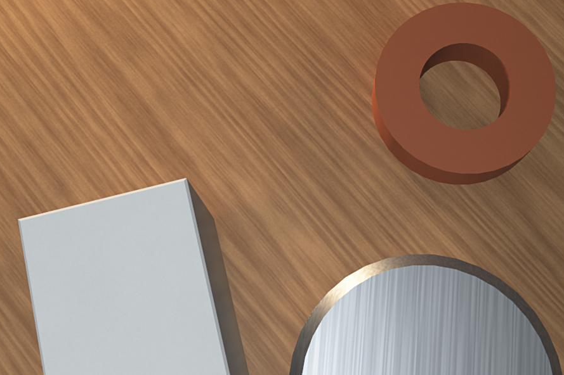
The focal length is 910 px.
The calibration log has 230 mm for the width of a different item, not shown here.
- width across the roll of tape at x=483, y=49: 66 mm.
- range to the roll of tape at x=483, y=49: 322 mm.
